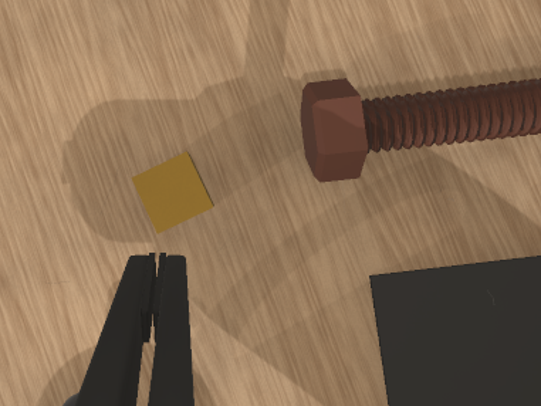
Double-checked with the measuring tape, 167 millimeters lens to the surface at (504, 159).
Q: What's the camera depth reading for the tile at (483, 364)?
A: 166 millimeters
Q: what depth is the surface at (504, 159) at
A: 167 millimeters
